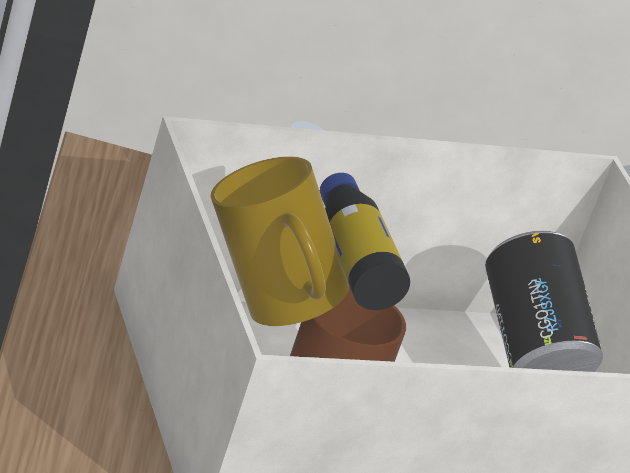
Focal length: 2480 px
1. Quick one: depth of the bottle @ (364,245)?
The depth at the bottle @ (364,245) is 1.88 m.
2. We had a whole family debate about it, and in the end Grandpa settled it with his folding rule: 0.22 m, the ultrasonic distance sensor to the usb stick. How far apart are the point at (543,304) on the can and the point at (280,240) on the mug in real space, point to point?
From the point at (543,304) on the can to the point at (280,240) on the mug it is 0.23 m.
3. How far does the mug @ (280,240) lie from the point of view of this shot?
The depth of the mug @ (280,240) is 1.86 m.
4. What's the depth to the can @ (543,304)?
The distance from the camera to the can @ (543,304) is 1.95 m.
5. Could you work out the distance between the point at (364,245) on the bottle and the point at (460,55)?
From the point at (364,245) on the bottle to the point at (460,55) it is 0.7 m.
